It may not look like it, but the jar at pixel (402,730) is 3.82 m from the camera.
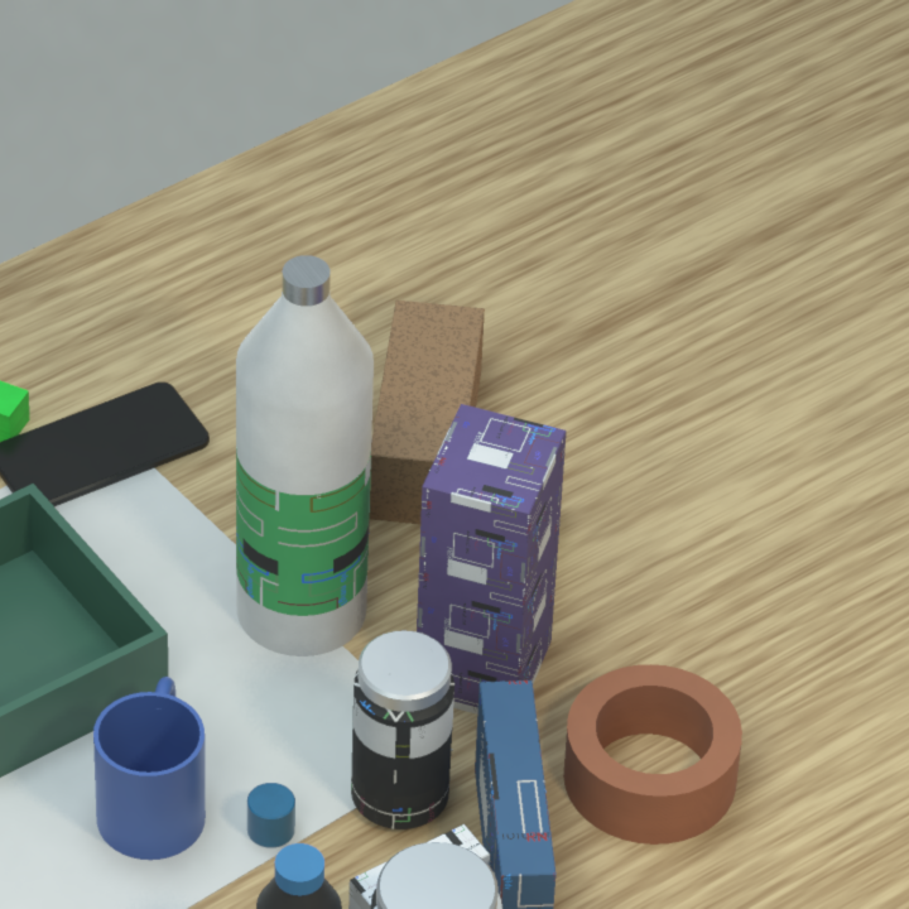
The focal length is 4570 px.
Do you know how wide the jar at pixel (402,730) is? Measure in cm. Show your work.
Distance = 382.0 cm, as given
Edges: (352, 728), (450, 731)
Size in pixels = sqrt((450 - 352)^2 + (731 - 728)^2) = 98 px
Real size = distance * size in pixels / focal length = 382.0 * 98 / 4570 = 8.2 cm
